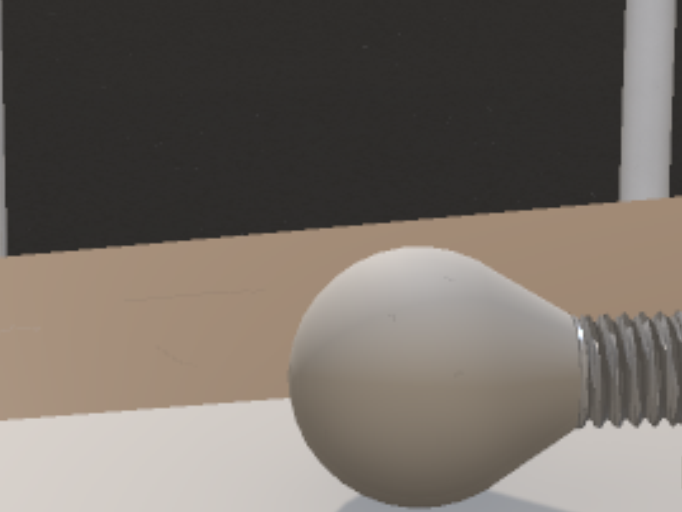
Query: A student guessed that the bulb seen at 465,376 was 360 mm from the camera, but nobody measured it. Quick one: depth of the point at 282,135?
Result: About 2783 mm.
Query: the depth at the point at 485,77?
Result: About 2934 mm.
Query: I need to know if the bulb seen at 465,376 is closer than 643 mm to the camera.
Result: Yes.
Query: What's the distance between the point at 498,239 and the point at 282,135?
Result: About 2236 mm.
